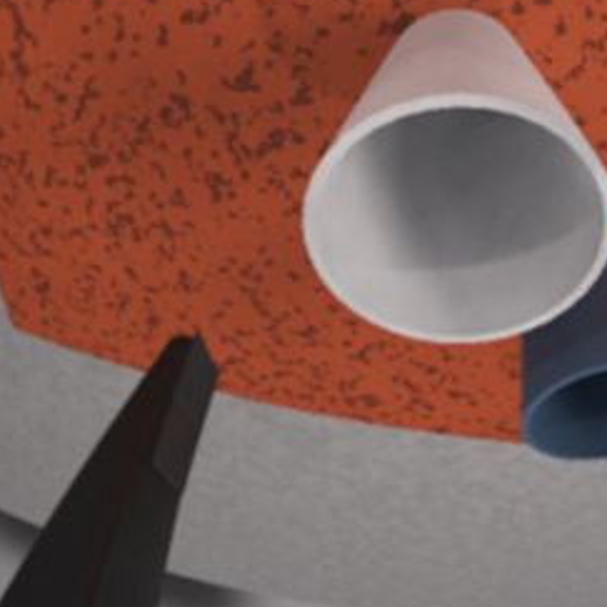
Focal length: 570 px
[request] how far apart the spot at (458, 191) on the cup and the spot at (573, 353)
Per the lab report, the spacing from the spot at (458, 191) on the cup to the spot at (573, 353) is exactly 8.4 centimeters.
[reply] 8.4 centimeters
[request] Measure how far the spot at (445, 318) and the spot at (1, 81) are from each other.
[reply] ~29.3 centimeters
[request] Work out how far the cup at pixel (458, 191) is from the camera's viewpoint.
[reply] ~23 centimeters
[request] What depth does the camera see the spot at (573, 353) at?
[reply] ~19.6 centimeters
